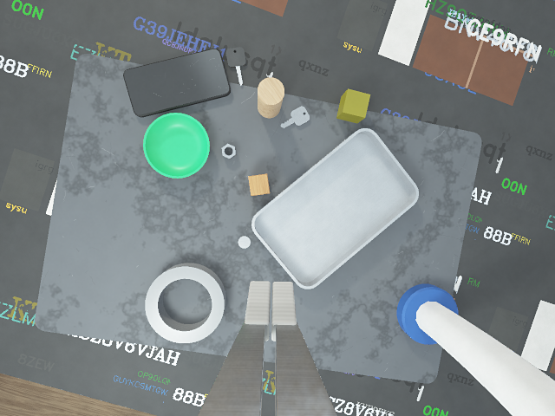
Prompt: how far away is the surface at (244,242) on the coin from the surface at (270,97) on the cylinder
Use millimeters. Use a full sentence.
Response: The vector from the surface at (270,97) on the cylinder to the surface at (244,242) on the coin has a length of 209mm.

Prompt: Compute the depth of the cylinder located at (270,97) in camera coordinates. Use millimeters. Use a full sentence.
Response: Seen from the camera, the cylinder located at (270,97) lies at a depth of 387mm.

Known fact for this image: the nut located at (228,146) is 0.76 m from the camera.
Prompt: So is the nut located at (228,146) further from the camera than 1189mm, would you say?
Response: no

